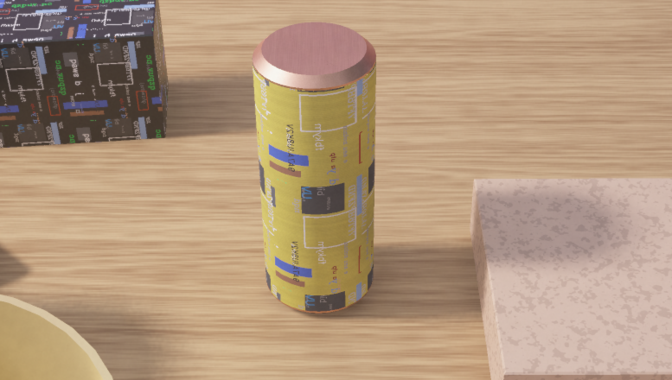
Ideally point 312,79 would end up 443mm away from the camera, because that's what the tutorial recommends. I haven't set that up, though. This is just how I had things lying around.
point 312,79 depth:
458mm
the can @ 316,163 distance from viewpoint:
480mm
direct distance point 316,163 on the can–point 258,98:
37mm
